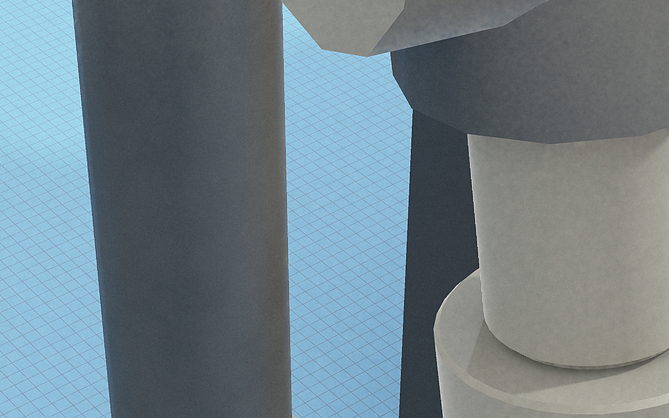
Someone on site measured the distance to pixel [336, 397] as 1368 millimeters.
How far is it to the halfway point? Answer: 684 millimeters
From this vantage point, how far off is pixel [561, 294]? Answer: roughly 482 millimeters
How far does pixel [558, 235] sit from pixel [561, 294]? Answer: roughly 17 millimeters
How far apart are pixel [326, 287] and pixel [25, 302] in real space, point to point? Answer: roughly 233 millimeters
